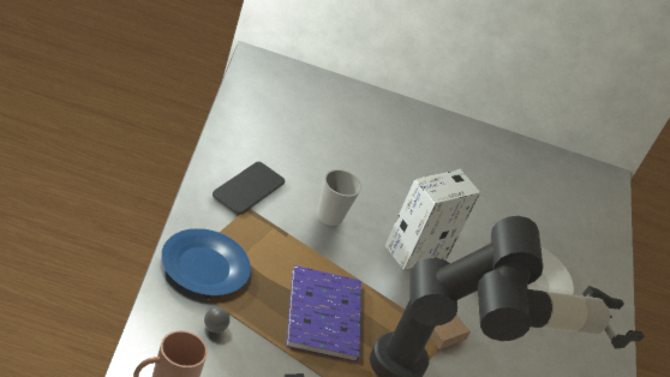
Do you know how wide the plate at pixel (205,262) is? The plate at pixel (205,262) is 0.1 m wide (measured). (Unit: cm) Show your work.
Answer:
Real size = 10.0 cm (from the question)
Answer: 10.0 cm
